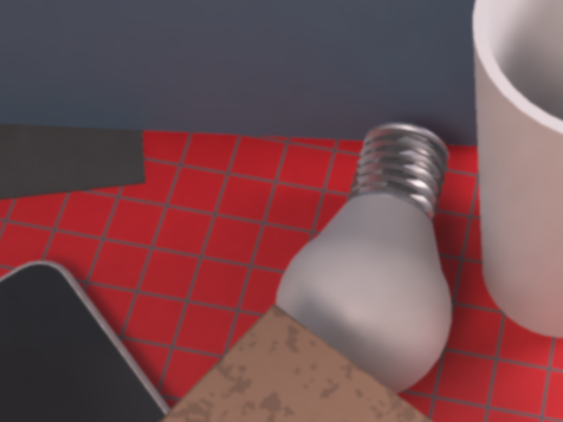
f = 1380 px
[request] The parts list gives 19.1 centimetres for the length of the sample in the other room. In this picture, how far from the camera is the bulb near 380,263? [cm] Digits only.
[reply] 35.2
